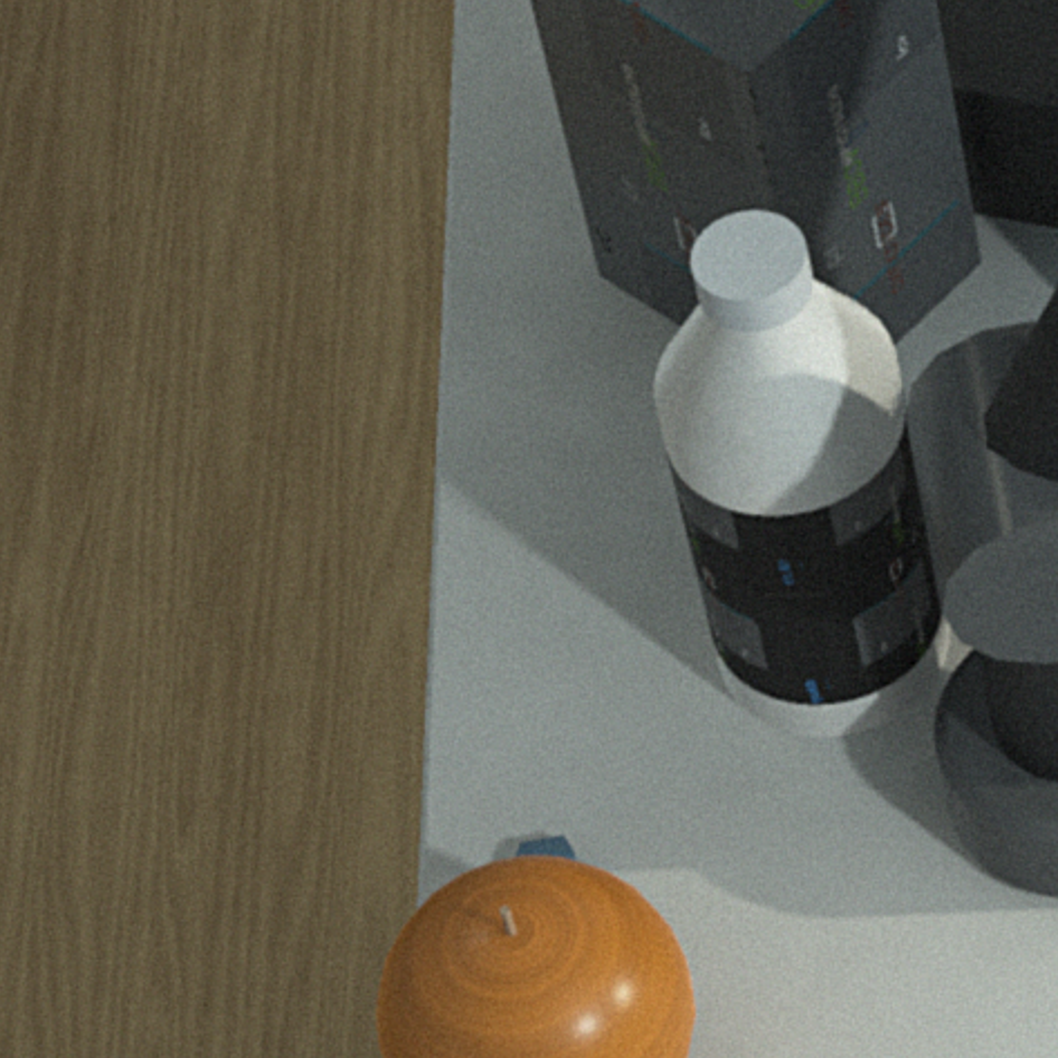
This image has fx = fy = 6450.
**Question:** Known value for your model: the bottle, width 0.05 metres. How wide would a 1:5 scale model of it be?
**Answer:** 0.01 metres.

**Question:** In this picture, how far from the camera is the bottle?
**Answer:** 1.35 metres.

